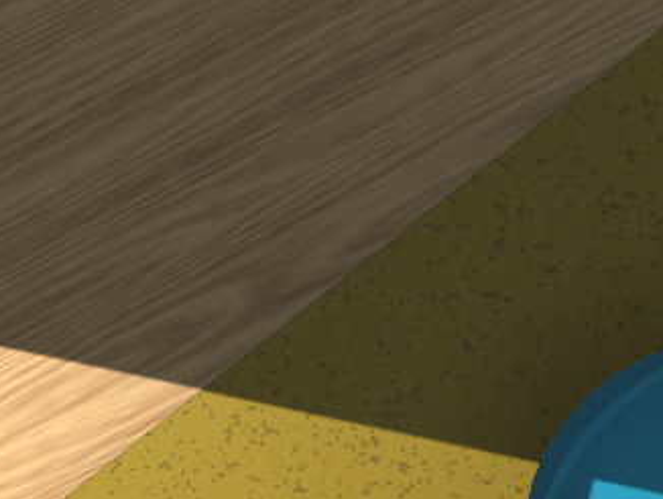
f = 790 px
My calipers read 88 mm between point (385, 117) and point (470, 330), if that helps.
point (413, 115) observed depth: 297 mm
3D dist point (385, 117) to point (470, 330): 88 mm
